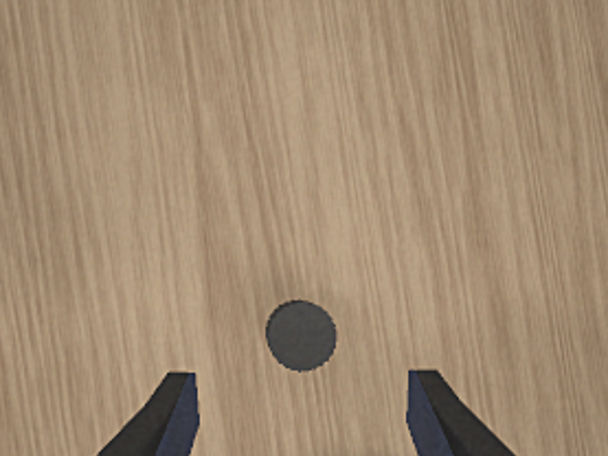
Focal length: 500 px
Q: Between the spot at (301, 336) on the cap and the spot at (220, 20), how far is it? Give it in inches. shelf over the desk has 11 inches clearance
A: 6
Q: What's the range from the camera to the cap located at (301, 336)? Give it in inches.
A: 8.3
